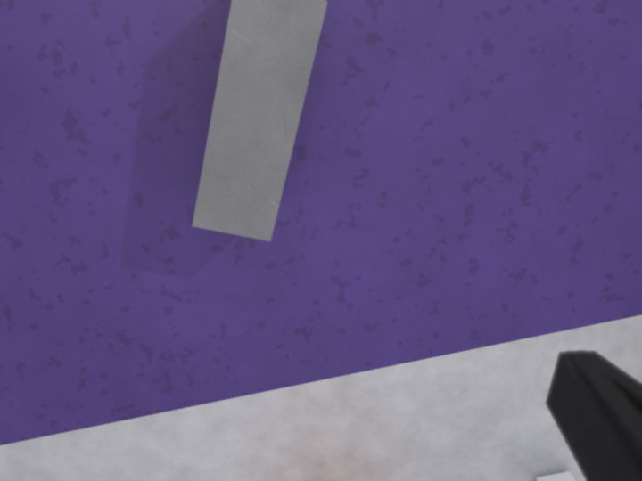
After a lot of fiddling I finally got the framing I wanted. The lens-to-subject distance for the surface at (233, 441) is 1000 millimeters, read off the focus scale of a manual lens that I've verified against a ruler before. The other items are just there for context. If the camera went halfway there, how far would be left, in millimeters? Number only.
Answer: 500
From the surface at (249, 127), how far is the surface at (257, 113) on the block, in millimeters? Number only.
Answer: 6
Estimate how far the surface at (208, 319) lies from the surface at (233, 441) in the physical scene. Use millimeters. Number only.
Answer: 779
